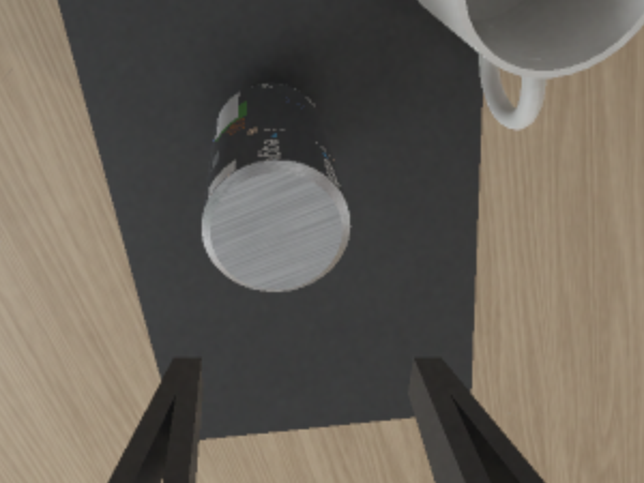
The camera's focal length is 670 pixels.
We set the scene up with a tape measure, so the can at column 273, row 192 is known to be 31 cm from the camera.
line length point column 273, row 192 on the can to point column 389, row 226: 18 cm
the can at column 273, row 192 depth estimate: 31 cm
